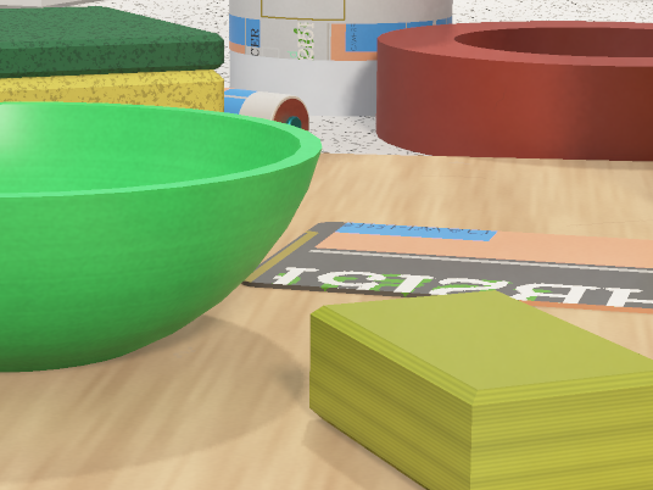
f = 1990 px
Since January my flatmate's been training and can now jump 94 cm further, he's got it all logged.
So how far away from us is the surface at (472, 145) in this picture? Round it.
46 cm
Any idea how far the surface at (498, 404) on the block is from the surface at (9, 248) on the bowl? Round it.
7 cm
